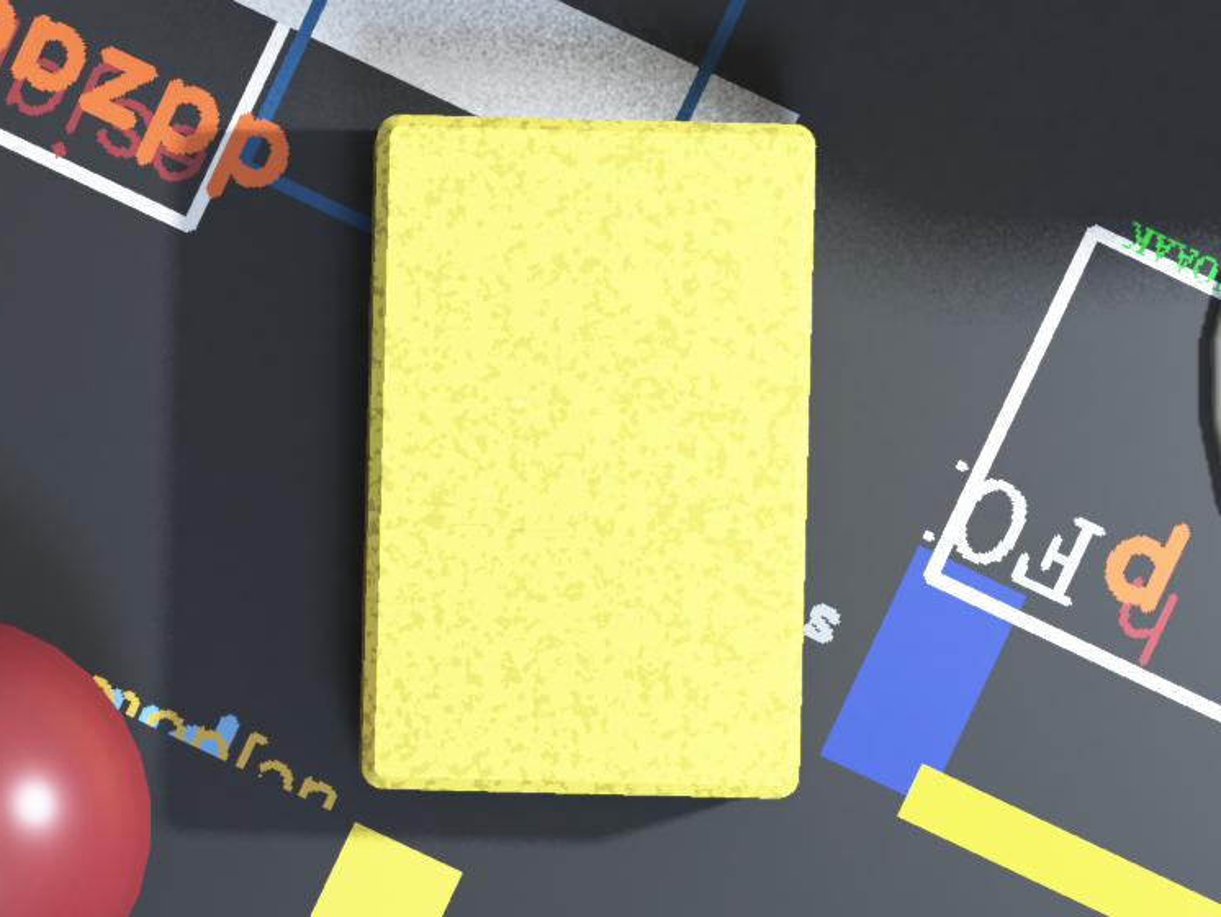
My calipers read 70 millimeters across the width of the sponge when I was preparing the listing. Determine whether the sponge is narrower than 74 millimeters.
Yes
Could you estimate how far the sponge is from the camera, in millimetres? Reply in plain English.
Depth: 867 millimeters.
